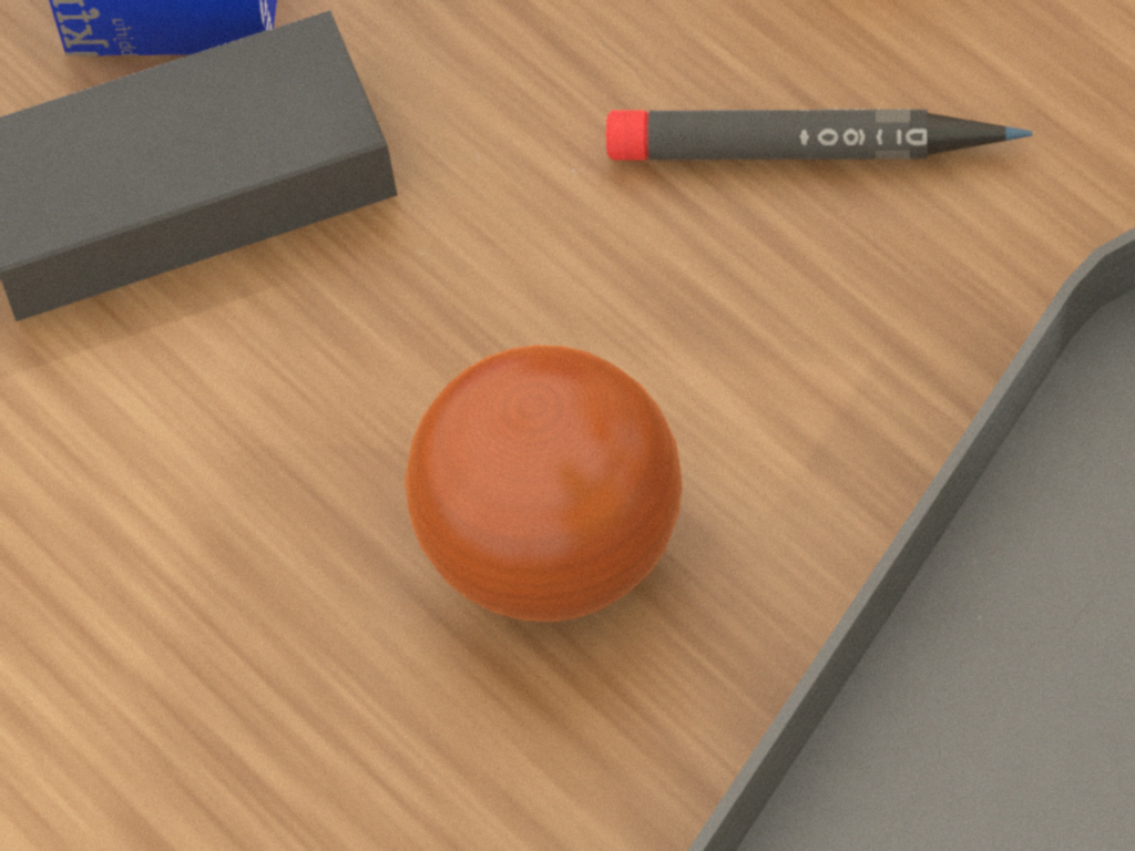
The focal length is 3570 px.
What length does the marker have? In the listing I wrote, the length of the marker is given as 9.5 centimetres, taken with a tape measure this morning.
9.5 centimetres.
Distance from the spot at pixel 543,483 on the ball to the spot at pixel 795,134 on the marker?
About 13.5 centimetres.
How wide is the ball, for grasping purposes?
About 5.5 centimetres.
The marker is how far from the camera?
About 79.9 centimetres.
